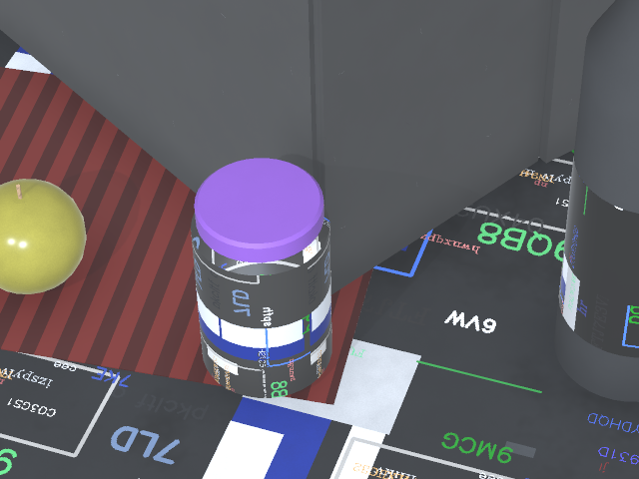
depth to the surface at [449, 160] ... 1.203 m
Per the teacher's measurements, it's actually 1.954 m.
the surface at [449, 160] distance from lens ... 1.954 m
